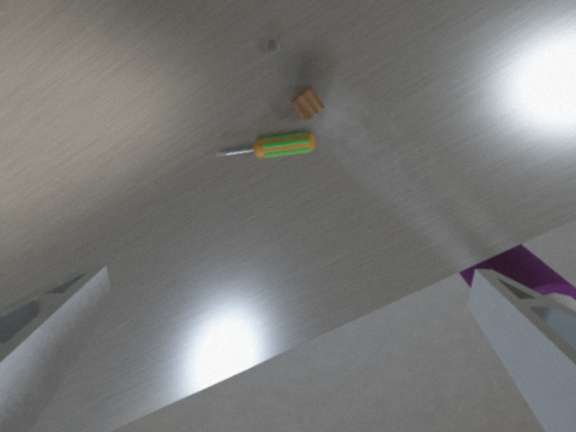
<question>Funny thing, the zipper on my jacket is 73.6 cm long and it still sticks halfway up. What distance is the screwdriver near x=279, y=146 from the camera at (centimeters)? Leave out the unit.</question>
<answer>35.5</answer>
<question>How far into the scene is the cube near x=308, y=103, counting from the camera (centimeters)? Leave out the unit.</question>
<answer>33.6</answer>
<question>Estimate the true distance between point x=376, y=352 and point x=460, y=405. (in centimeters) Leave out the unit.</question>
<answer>41.8</answer>
